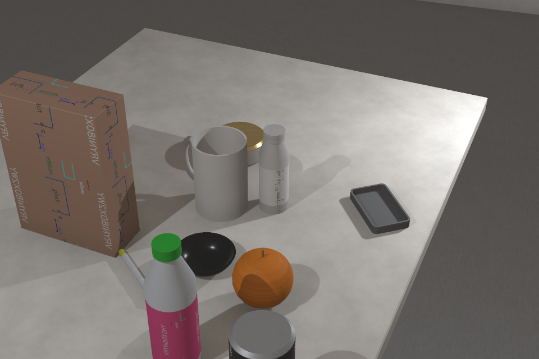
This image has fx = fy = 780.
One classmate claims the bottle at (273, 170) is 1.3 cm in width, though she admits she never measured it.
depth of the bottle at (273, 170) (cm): 106.2
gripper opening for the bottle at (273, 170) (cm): 4.1
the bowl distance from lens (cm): 103.3
